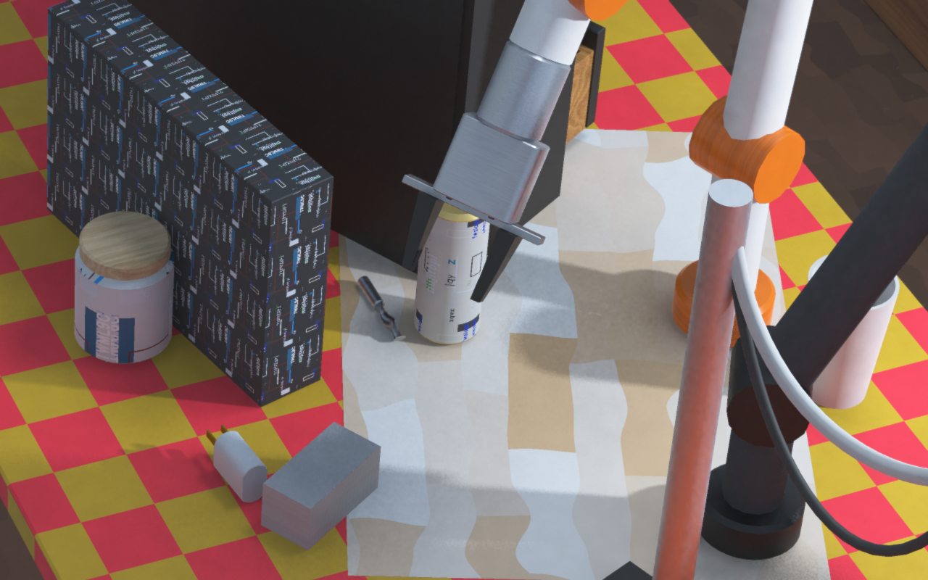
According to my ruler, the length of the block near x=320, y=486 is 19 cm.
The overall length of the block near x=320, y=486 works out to 19 cm.
